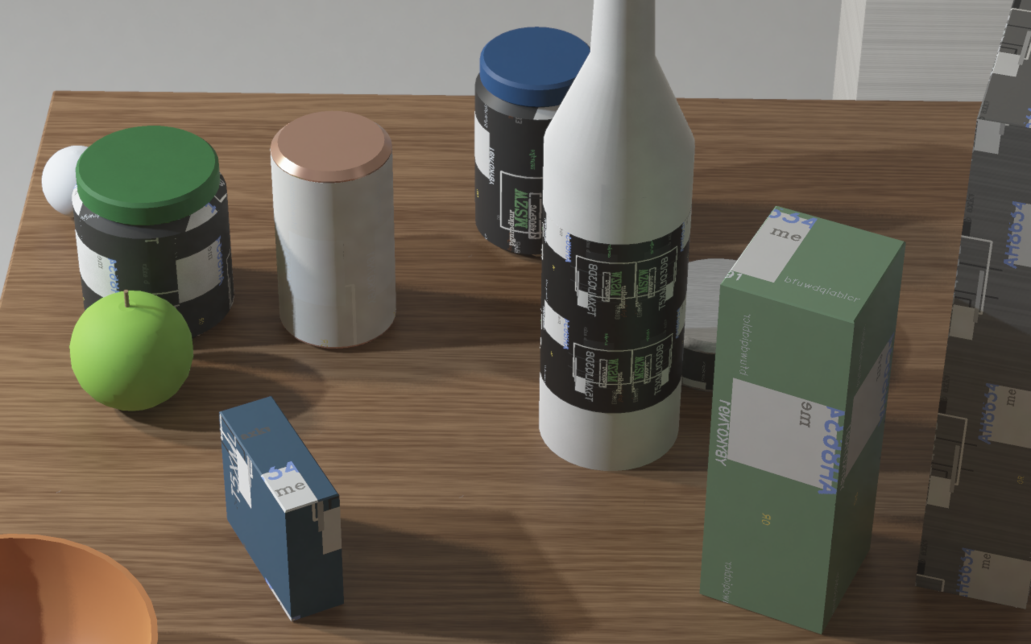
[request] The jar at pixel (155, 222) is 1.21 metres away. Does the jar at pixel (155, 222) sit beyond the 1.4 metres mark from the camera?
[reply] Nope.
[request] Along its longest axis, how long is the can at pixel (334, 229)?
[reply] Around 0.11 metres.
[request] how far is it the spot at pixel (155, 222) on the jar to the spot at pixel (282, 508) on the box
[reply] Around 0.19 metres.
